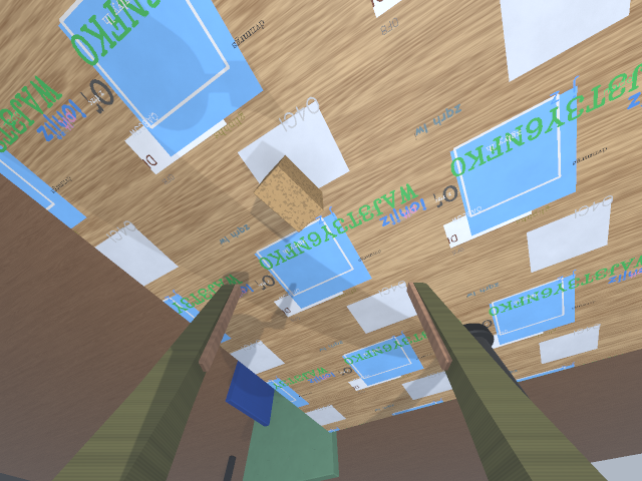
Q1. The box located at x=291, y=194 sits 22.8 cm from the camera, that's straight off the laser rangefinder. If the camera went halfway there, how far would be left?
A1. It works out to 11.4 cm.

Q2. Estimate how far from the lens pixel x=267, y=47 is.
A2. The camera is 21.8 cm from pixel x=267, y=47.

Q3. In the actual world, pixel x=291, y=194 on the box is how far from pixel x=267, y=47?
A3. I get 14.2 cm.

